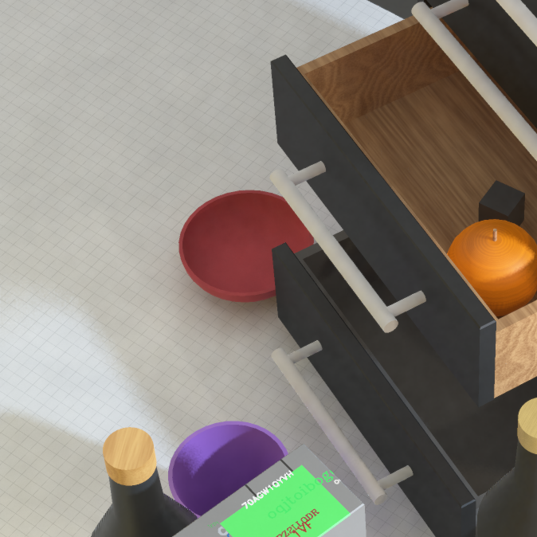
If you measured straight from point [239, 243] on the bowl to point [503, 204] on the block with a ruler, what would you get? 1.1 ft
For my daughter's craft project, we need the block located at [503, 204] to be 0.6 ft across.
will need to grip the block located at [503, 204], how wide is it 0.1 ft
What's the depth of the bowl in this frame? 6 ft
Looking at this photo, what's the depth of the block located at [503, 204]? 5.1 ft
